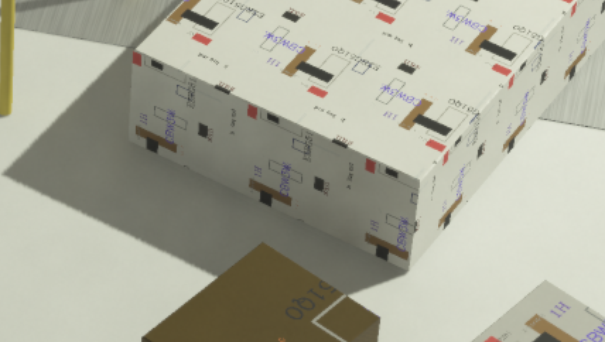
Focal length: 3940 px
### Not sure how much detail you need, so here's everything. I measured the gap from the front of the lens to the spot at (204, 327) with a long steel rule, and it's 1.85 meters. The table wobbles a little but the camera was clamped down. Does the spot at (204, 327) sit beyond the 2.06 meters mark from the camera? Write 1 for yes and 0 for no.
0

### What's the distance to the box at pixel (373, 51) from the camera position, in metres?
1.95

